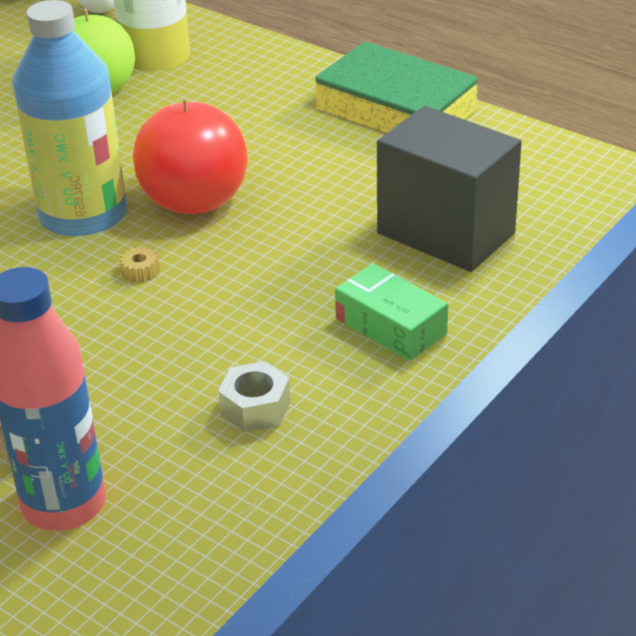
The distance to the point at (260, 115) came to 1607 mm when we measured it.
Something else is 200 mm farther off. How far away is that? 1807 mm
